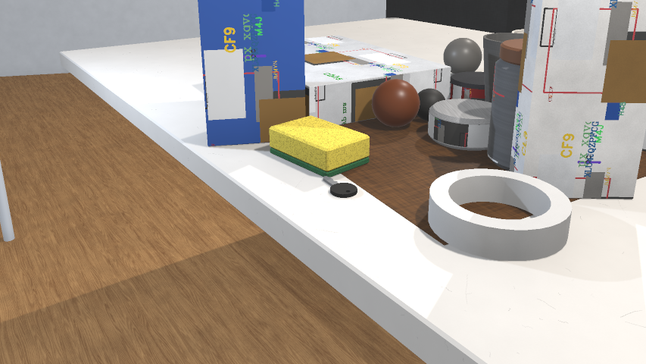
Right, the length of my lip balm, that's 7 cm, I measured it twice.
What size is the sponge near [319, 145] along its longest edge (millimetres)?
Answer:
roughly 103 mm
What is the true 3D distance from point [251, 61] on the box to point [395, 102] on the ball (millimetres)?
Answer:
roughly 168 mm
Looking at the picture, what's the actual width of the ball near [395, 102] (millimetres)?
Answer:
roughly 54 mm
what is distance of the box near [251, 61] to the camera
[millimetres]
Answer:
roughly 569 mm
